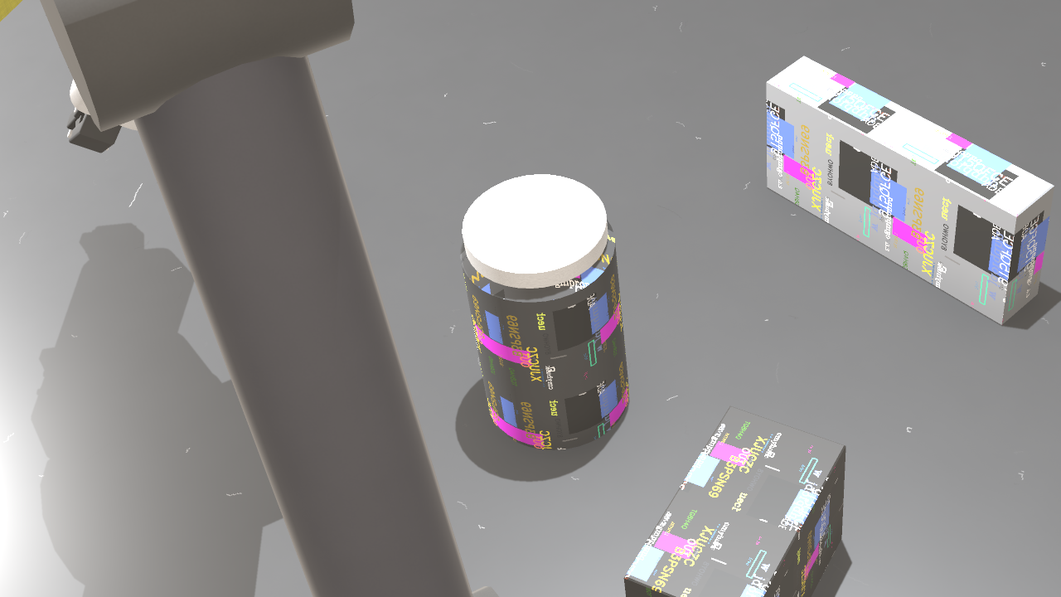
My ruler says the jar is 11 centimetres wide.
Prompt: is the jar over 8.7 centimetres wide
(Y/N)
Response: Y

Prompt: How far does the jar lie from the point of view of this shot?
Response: The jar has a depth from the camera of 118.5 centimetres.

